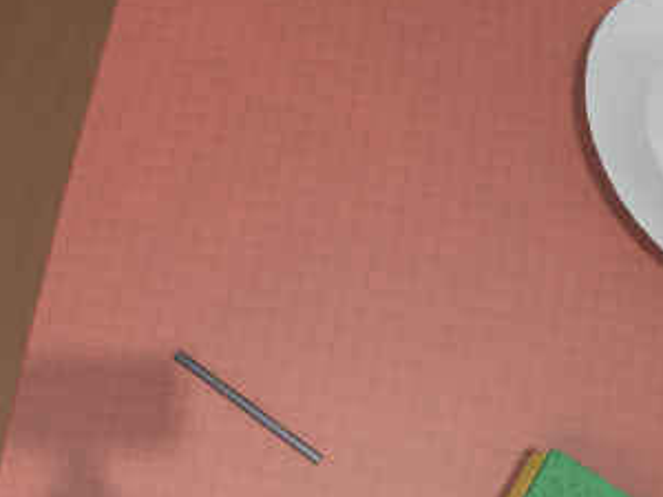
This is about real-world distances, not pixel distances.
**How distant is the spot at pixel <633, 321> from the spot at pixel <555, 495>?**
That's roughly 0.104 m.

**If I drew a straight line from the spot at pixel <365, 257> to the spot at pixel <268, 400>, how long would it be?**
Roughly 0.083 m in a straight line.

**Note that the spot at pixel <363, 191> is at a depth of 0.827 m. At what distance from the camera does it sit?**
The answer is 0.827 m.

